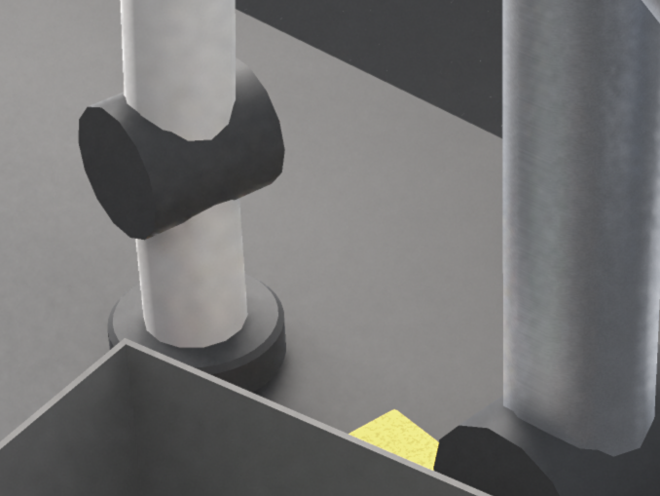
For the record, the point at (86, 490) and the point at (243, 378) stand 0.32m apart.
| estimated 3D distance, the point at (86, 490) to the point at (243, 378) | 0.32m |
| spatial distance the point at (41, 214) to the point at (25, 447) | 0.61m |
